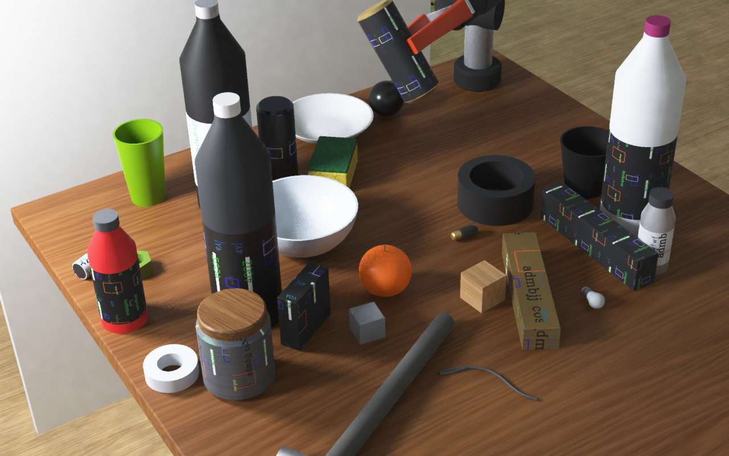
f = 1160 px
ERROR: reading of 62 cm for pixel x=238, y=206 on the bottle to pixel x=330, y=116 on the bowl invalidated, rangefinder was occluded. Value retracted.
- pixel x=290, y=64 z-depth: 209 cm.
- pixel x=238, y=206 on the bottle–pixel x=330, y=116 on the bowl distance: 56 cm.
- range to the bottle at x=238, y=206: 134 cm.
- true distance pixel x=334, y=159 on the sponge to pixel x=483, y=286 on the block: 36 cm.
